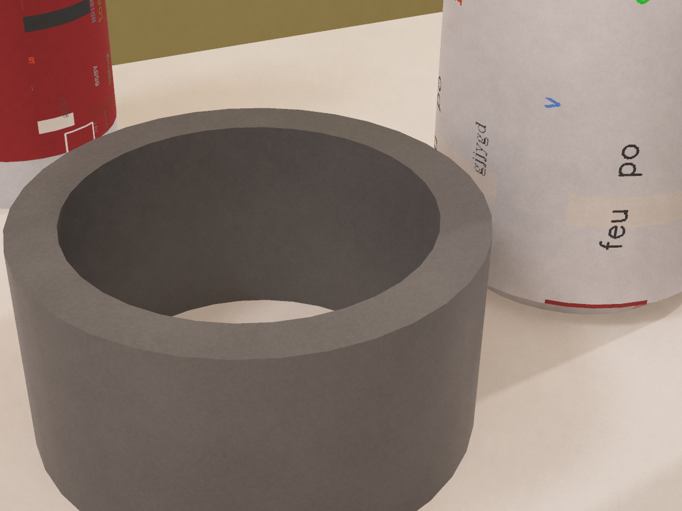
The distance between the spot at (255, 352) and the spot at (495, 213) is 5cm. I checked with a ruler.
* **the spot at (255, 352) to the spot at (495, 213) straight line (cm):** 5
